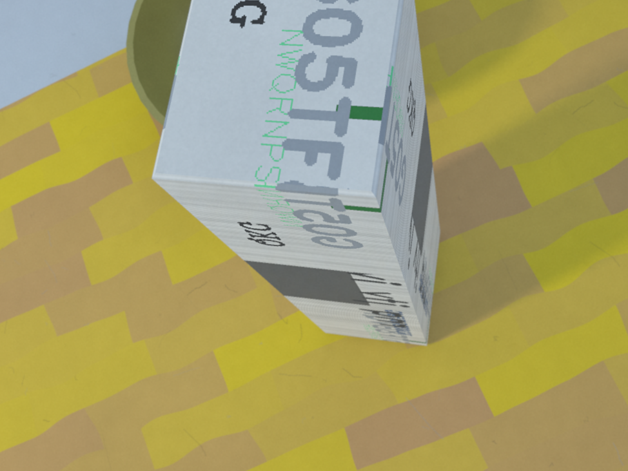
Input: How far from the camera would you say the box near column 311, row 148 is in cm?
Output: 12.6 cm
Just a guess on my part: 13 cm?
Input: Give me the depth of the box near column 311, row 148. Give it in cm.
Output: 12.6 cm
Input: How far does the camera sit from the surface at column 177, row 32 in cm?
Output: 32.7 cm
